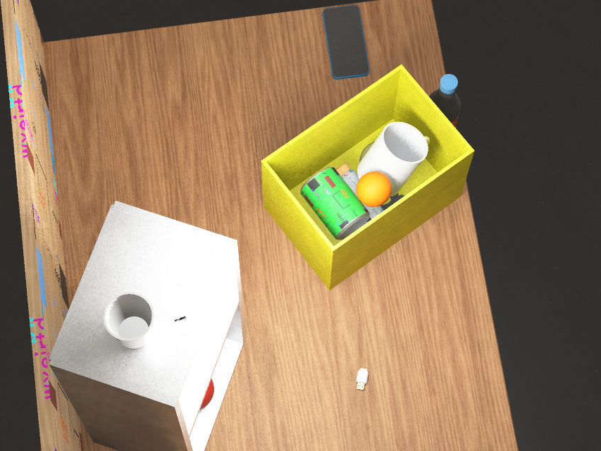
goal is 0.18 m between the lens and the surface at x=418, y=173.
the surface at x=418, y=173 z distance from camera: 2.86 m
